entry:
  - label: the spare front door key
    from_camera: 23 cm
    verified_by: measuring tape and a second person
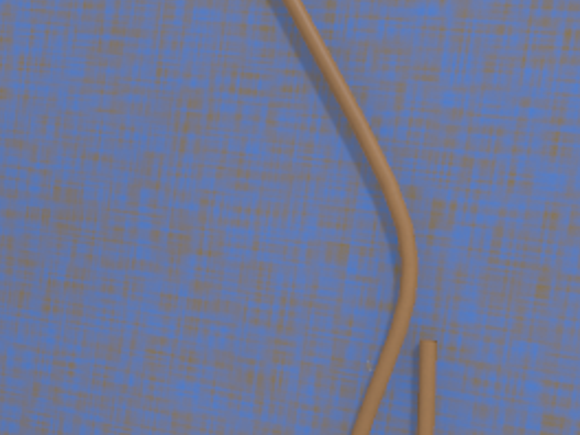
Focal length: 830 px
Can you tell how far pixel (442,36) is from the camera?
approximately 20.1 cm
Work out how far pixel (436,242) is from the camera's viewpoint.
approximately 20.1 cm
